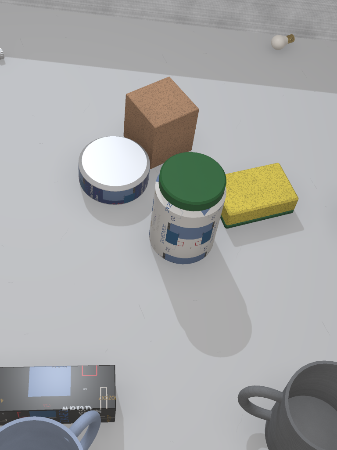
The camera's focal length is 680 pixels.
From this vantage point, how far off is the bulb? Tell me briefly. I'd estimate 98.1 centimeters.
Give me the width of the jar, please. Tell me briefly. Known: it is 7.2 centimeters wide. No need to estimate: it's 7.2 centimeters.
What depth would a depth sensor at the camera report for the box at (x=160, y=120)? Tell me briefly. The depth is 79 centimeters.
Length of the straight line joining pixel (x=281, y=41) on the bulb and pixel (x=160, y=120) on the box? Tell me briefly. I get 29.4 centimeters.
